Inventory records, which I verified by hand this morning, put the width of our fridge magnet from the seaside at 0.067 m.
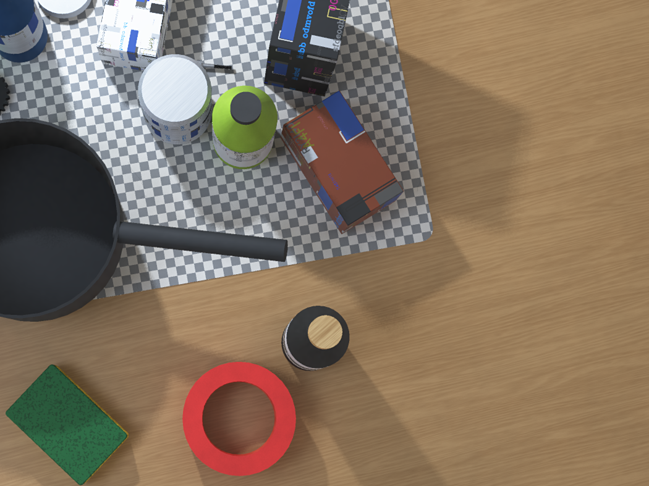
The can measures 0.07 m across.
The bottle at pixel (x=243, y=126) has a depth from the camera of 1.4 m.
